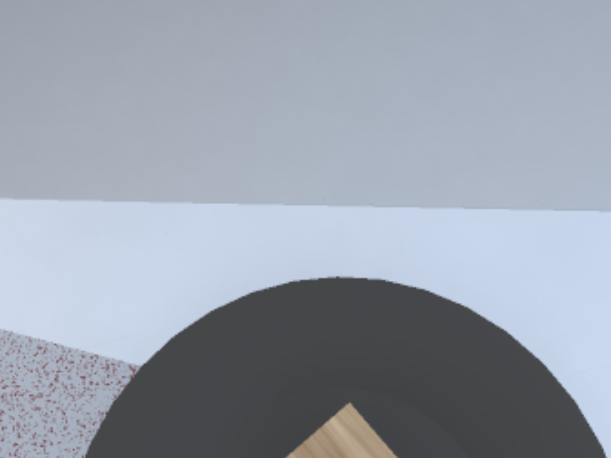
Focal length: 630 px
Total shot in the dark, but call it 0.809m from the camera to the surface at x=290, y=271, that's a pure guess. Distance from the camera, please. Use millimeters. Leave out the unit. 321
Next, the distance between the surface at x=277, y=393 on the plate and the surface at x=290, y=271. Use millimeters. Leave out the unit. 64
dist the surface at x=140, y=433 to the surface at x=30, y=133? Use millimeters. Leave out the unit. 1095
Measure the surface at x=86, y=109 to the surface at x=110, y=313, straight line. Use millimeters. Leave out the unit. 1021
